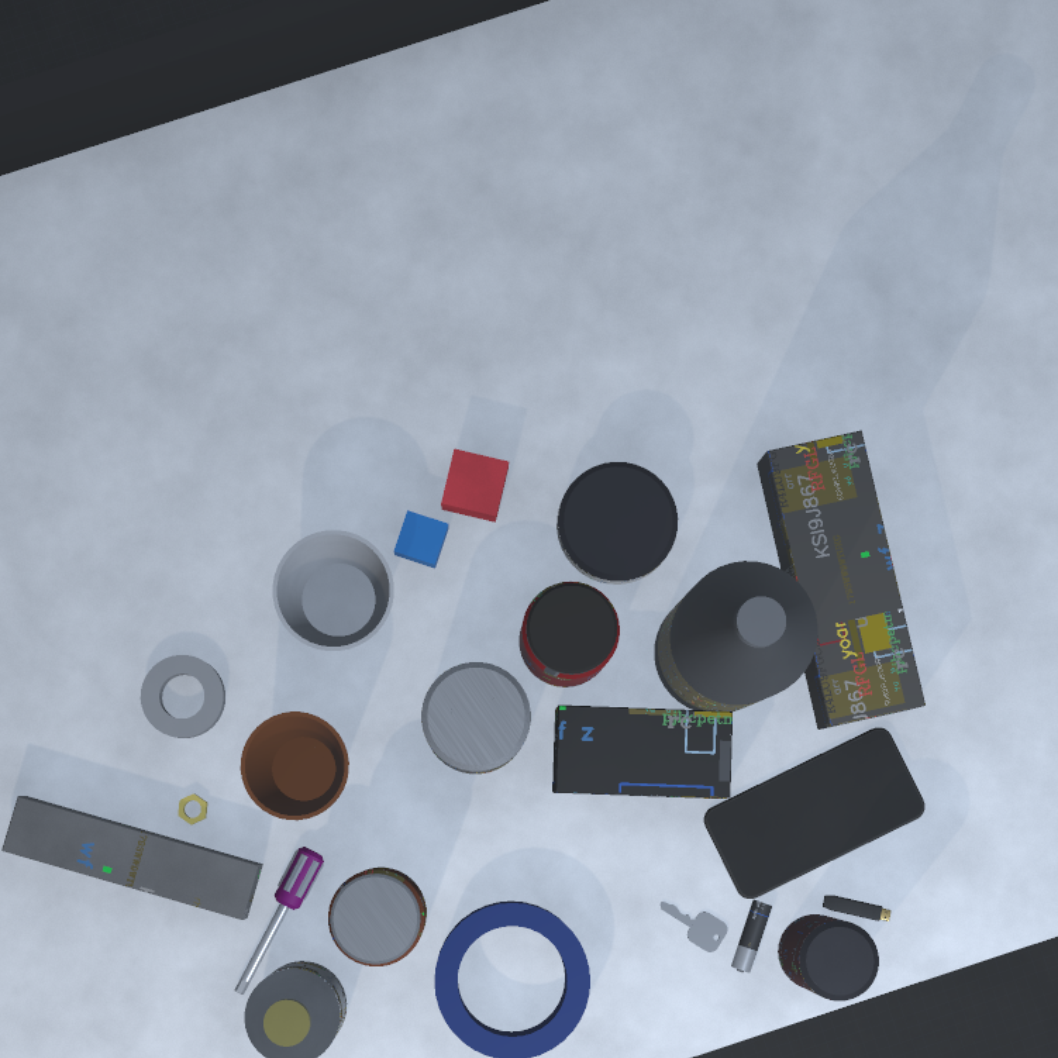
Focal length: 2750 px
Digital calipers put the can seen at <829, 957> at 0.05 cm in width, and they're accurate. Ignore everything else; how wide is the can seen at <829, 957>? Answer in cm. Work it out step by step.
0.05 cm can't be right, so I'll go by the picture.
Distance from the camera ≈ 181.8 cm
Edges: (811, 991), (845, 922)
Apparent span = √((845 - 811)² + (991 - 922)²) = 77 px
Real span = distance from the camera × apparent span / focal length = 181.8 × 77 / 2750 = 5.1 cm
